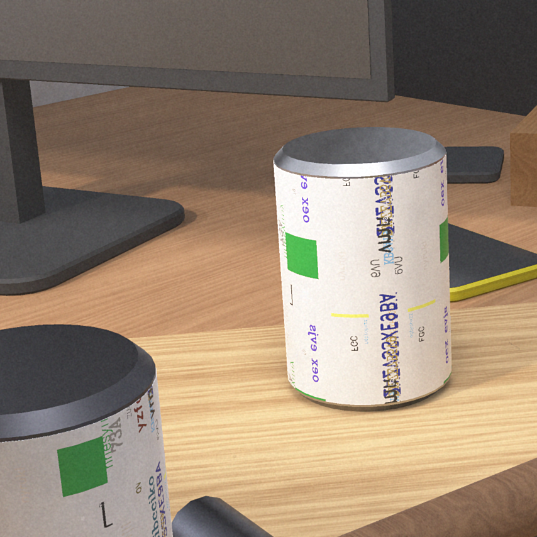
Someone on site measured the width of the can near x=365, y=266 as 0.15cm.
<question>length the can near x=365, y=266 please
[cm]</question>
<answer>My estimate is 12.5cm.</answer>
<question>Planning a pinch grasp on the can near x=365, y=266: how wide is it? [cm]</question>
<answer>0.15cm can't be right. It looks like about 7.2cm.</answer>
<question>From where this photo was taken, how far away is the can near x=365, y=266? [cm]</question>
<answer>The can near x=365, y=266 sits about 57.5cm away.</answer>
